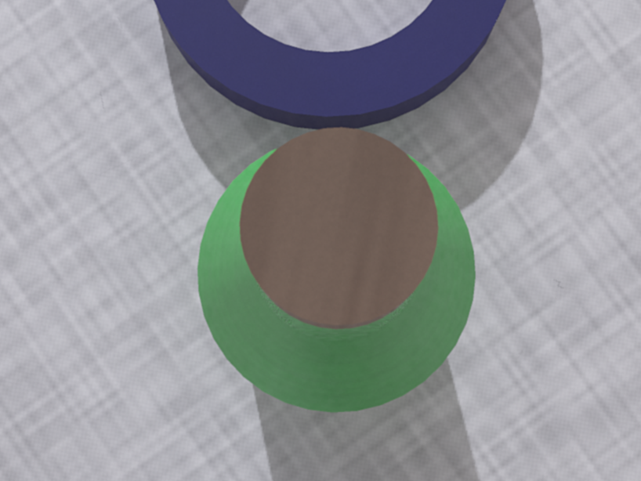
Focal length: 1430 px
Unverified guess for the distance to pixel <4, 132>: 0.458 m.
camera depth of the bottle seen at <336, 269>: 0.215 m
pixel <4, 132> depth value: 0.452 m
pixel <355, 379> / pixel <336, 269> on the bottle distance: 0.076 m
